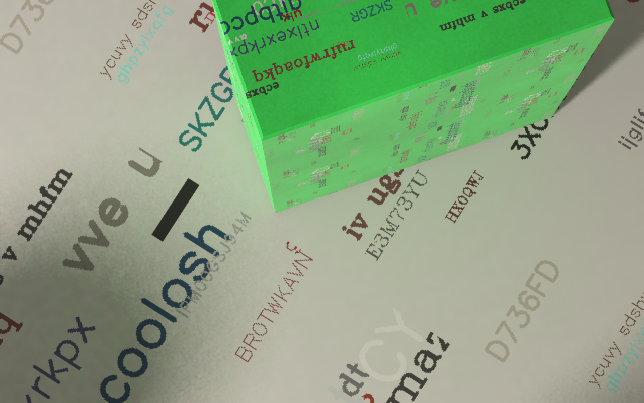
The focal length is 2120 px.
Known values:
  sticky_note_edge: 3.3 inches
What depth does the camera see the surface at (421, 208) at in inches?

26.8

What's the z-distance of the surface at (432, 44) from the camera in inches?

21

